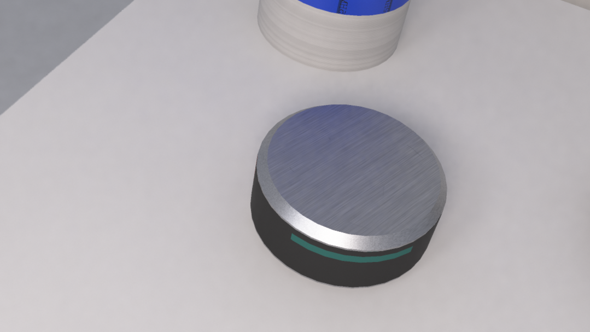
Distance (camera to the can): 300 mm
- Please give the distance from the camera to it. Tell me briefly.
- 300 mm from the camera.
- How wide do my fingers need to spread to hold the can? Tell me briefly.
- 79 mm wide.
